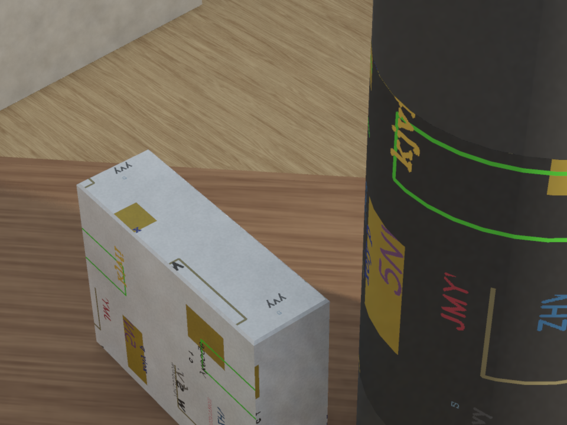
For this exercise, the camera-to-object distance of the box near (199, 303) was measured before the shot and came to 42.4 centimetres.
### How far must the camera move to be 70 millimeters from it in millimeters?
354 millimeters.

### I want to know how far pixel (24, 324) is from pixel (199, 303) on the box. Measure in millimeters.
112 millimeters.

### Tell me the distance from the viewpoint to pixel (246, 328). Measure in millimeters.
411 millimeters.

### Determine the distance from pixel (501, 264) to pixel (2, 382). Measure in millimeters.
203 millimeters.

